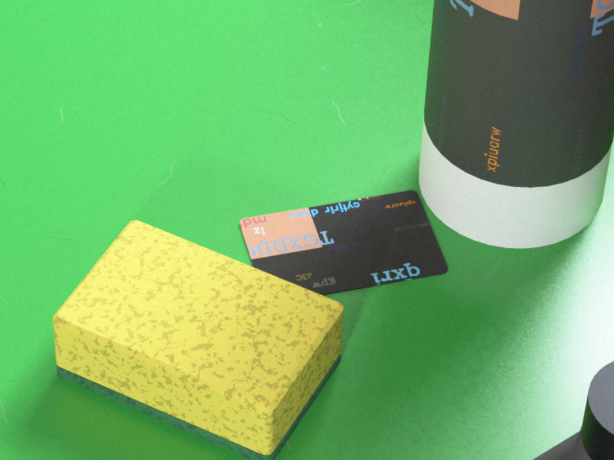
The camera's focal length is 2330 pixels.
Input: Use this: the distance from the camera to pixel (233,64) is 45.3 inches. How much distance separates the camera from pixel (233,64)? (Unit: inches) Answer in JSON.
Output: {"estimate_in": 45.3}
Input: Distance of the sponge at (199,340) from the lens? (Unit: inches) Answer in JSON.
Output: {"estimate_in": 38.4}
